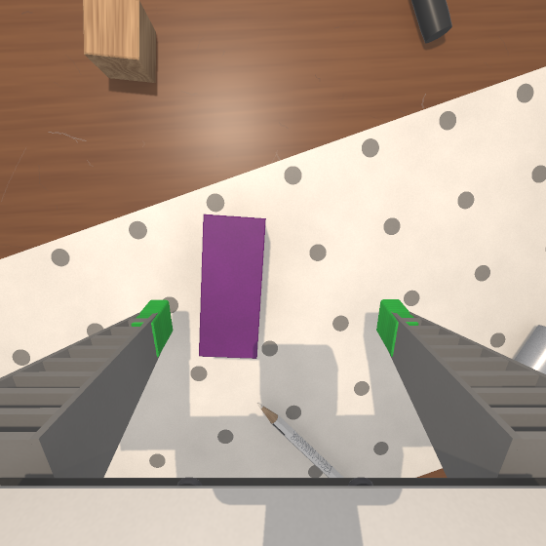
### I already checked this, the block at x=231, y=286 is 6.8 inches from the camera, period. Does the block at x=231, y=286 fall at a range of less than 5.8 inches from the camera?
no

